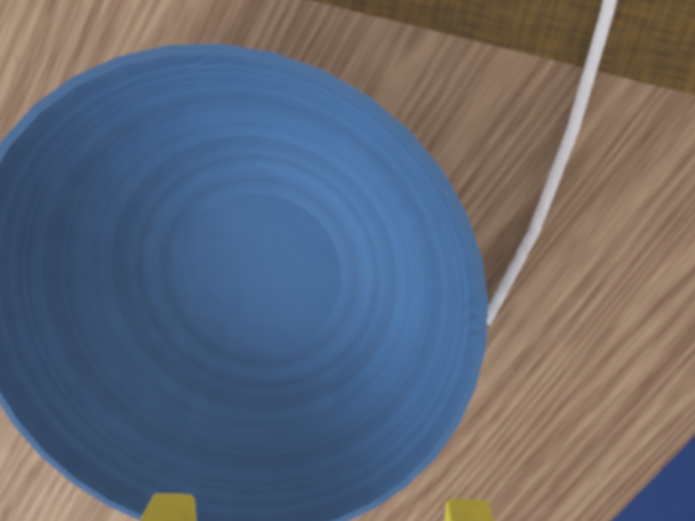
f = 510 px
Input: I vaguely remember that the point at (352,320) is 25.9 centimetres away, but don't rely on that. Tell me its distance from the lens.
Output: around 24.6 centimetres
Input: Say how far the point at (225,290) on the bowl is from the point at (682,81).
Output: around 22.3 centimetres
